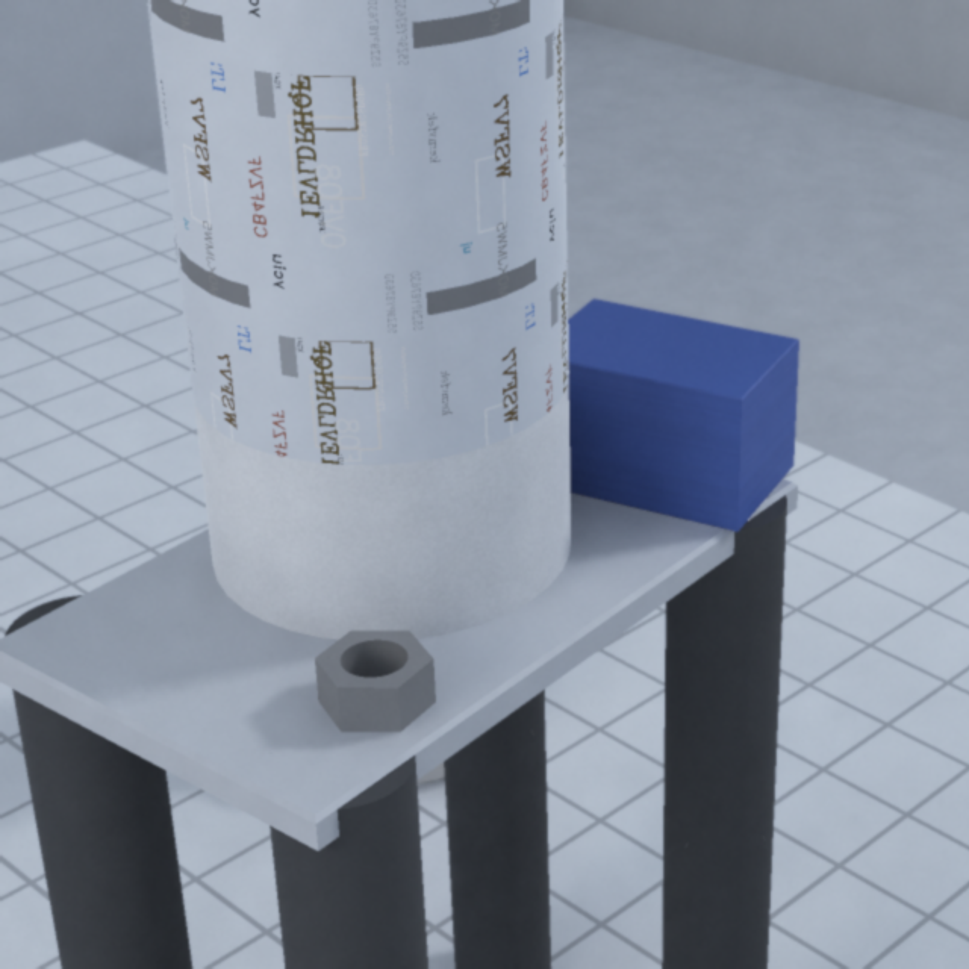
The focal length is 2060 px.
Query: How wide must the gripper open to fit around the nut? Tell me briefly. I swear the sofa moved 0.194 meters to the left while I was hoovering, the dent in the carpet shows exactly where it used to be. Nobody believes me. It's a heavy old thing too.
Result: Probably around 0.021 meters.
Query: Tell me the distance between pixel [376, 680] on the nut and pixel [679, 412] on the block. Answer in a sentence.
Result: They're about 0.097 meters apart.
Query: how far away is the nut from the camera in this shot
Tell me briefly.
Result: 0.38 meters from the camera.
